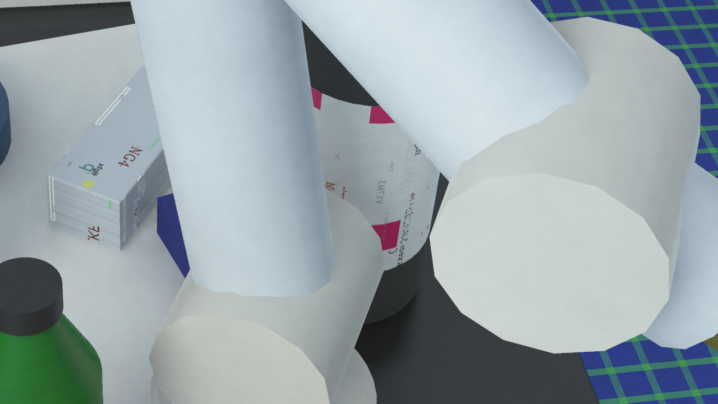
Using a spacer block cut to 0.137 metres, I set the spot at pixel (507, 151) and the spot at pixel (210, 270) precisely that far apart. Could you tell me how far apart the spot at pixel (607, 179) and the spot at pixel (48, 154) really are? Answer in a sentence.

I get 0.354 metres.

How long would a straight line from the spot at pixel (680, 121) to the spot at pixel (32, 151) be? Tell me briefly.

0.344 metres

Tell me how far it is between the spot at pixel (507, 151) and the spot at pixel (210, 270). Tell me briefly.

Straight line: 0.137 metres.

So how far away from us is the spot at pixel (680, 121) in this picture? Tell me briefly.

0.415 metres from the camera.

